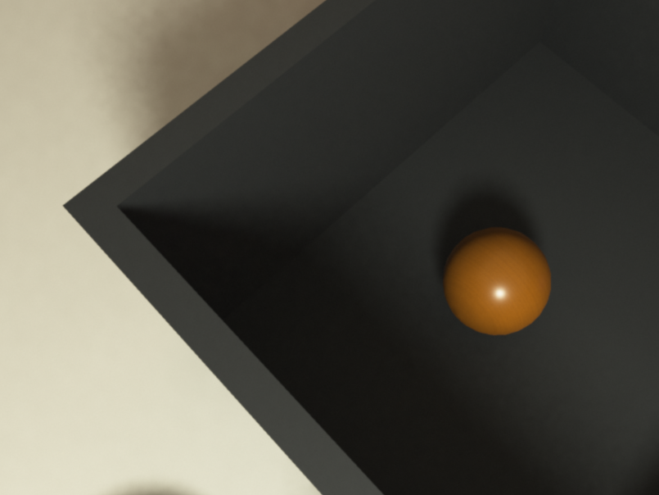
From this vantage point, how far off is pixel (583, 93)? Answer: The camera is 48.3 cm from pixel (583, 93).
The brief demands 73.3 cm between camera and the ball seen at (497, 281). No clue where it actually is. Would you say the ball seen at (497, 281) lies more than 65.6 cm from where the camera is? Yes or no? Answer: no
